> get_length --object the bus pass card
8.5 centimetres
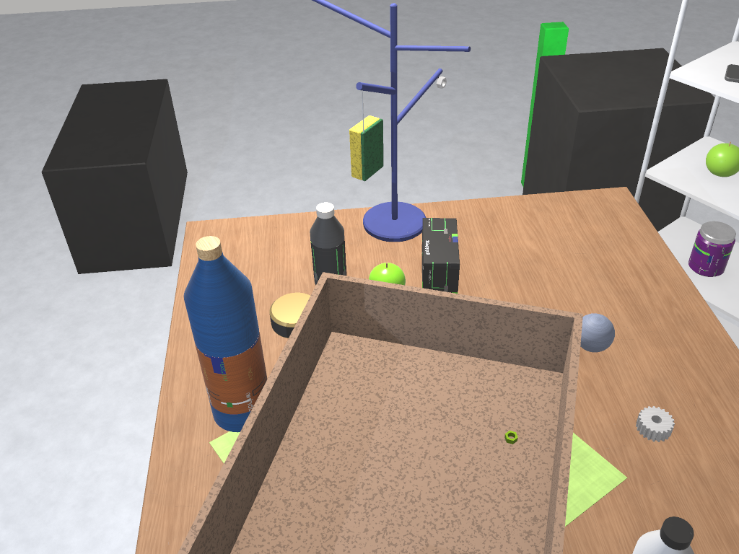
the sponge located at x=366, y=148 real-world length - 10.6 centimetres
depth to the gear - 103.7 centimetres
